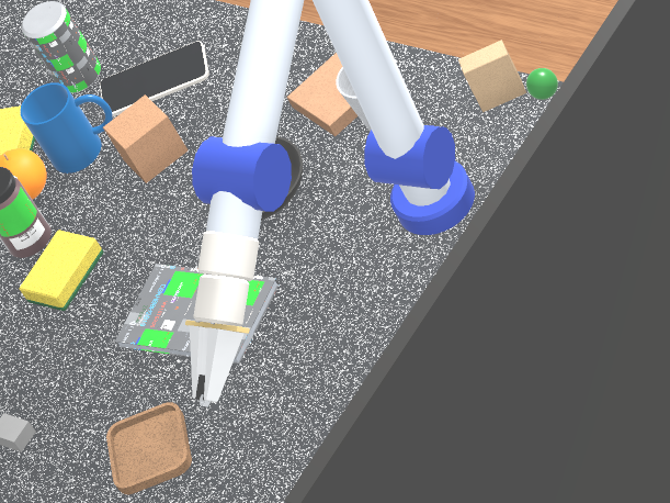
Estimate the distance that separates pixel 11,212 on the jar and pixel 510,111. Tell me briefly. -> roughly 0.66 m
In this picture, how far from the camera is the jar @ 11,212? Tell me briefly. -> 4.12 m.
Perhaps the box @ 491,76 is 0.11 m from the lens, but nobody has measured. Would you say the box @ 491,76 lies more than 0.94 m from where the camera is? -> yes
